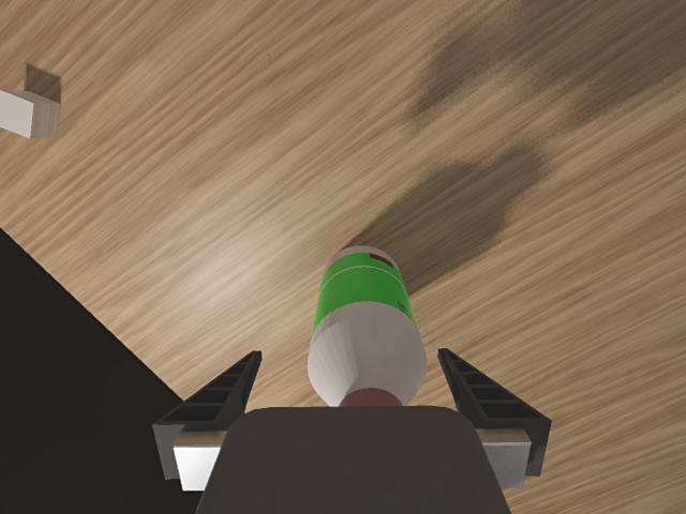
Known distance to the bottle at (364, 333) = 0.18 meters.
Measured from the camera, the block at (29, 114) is 0.23 meters away.
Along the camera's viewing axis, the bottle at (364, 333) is 0.18 meters out.
